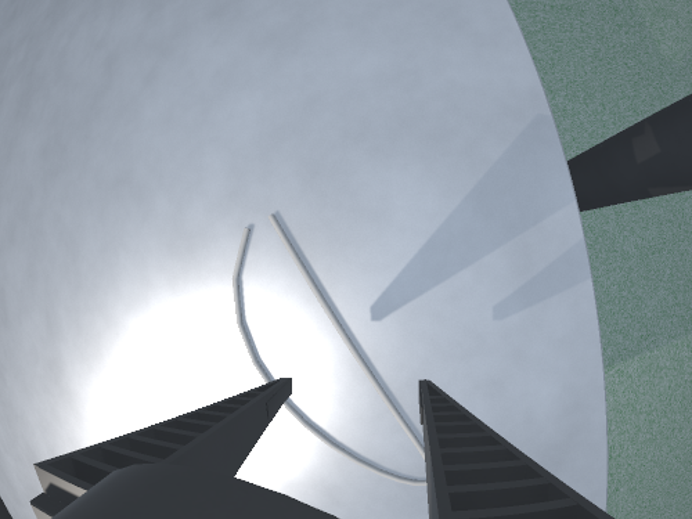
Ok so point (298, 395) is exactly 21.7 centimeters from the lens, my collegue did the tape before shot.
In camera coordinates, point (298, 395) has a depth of 21.7 centimeters.
